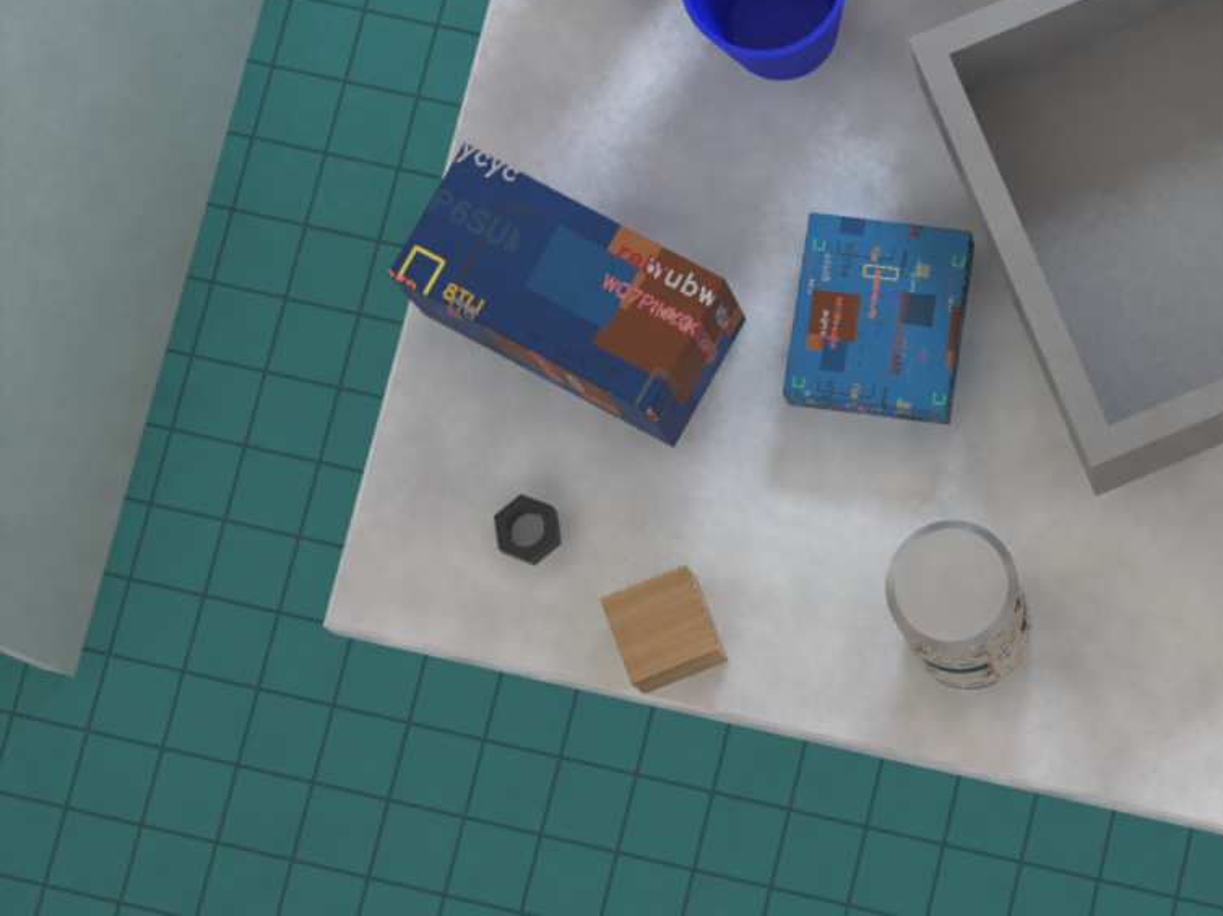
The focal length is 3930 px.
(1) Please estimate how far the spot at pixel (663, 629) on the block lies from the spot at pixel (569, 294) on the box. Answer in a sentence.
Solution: The segment joining the spot at pixel (663, 629) on the block and the spot at pixel (569, 294) on the box has a length of 0.5 feet.
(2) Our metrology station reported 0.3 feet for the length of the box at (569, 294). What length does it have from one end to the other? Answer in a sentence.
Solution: The true length of the box at (569, 294), not its pixel size, is 0.3 feet.
